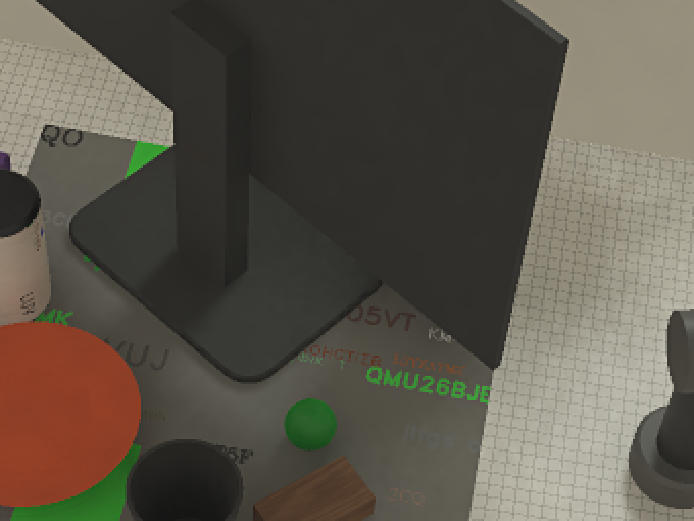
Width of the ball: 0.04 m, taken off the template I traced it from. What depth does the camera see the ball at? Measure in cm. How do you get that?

Real span ≈ 4.0 cm, as given
Endpoints: (284, 424), (335, 424)
Span in the image = 335 − 284 = 51 px
Focal length ≈ 1910 px
Depth = focal length × real span ÷ span in the image = 1910 × 4.0 ÷ 51 = 149.8 cm
